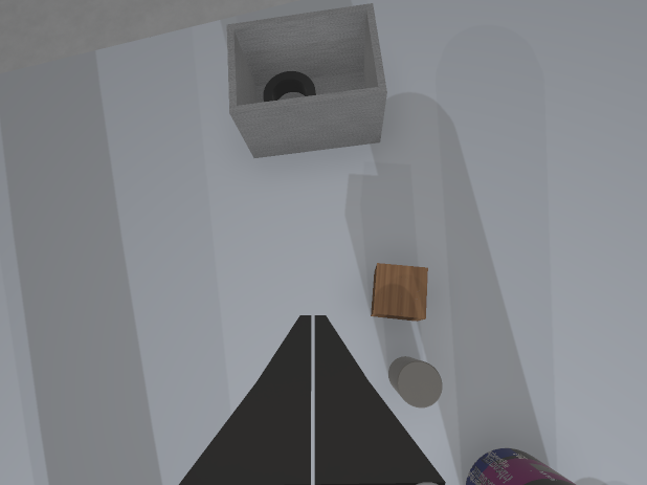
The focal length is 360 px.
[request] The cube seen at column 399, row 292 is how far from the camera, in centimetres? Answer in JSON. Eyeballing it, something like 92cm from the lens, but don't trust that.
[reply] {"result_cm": 26.9}
